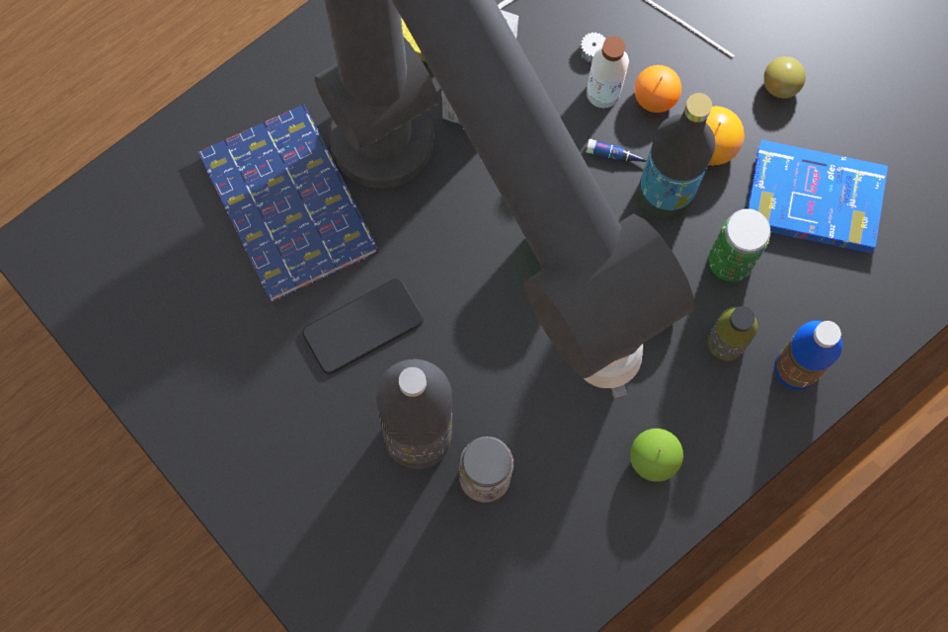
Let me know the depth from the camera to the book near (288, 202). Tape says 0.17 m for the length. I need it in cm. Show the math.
Real span = 17.0 cm, as given
Edge pixels: (252, 127), (325, 276)
Apparent span = √((325 - 252)² + (276 - 127)²) = 166 px
Focal length ≈ 1540 px
Depth = focal length · real span / apparent span = 1540 · 17.0 / 166 = 157.7 cm
